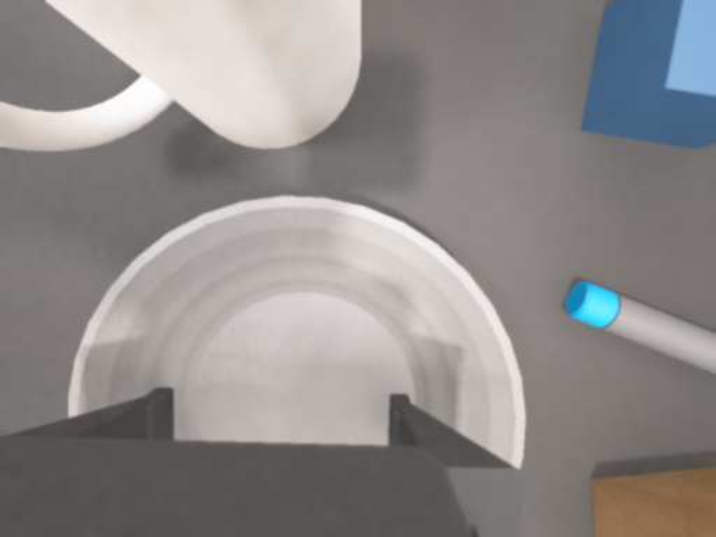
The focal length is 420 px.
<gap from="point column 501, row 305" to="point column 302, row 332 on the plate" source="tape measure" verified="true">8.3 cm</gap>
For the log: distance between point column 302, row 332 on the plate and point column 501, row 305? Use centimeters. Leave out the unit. 8.3
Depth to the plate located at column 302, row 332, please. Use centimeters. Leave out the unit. 16.9
